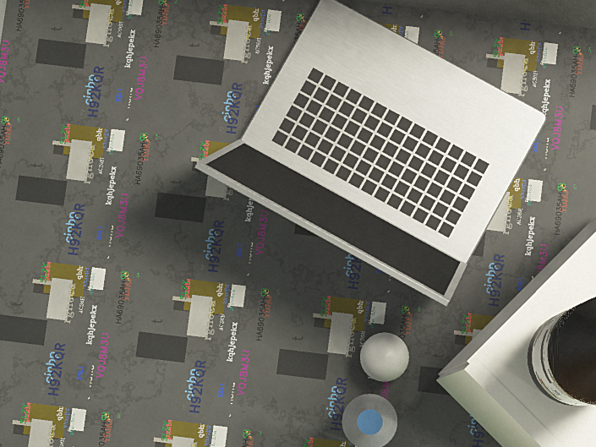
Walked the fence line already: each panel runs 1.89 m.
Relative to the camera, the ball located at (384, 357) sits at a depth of 1.9 m.
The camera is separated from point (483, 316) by 1.97 m.
